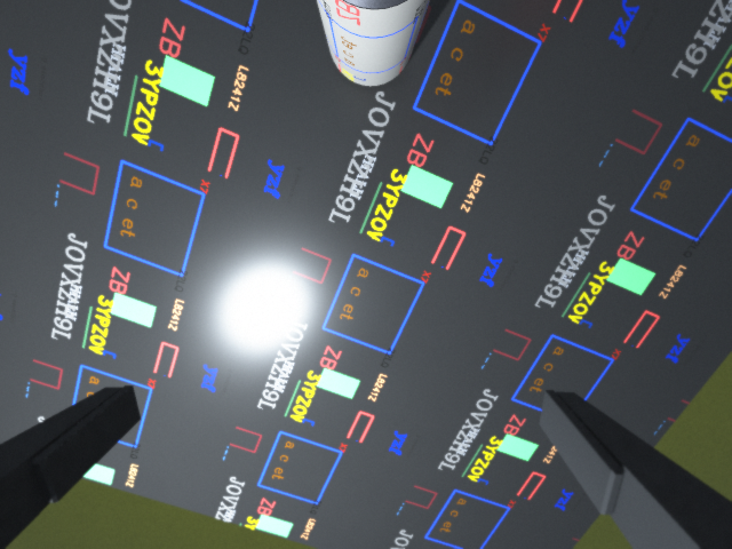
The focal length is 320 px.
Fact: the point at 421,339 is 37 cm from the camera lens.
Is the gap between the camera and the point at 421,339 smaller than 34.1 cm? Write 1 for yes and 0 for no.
0
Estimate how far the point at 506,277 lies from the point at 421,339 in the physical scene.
11.7 cm
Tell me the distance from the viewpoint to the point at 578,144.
31.4 cm
